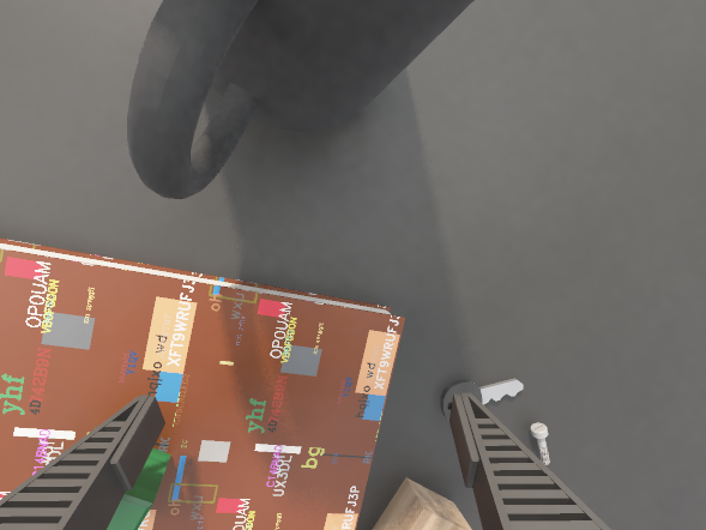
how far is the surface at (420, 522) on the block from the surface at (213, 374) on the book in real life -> About 10.6 cm.
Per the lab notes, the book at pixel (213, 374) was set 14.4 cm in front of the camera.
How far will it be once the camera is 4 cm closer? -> It works out to 10.4 cm.
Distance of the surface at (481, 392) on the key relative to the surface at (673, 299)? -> 12.9 cm
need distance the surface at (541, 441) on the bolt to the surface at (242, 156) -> Straight line: 20.1 cm.
